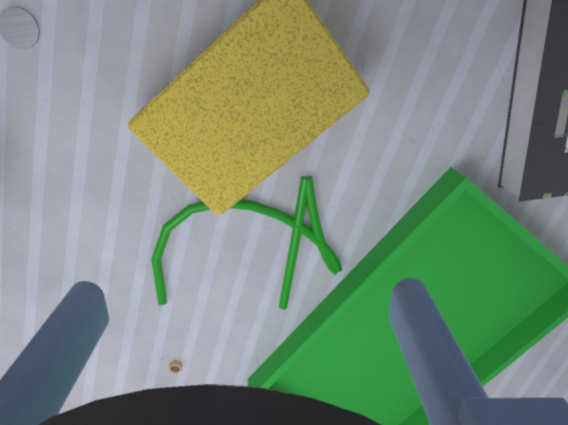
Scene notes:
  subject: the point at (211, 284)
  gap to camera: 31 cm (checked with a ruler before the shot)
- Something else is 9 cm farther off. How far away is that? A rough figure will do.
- 40 cm.
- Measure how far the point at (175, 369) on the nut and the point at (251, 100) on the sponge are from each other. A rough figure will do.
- 23 cm.
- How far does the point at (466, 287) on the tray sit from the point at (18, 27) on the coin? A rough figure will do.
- 34 cm.
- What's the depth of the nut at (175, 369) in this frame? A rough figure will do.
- 34 cm.
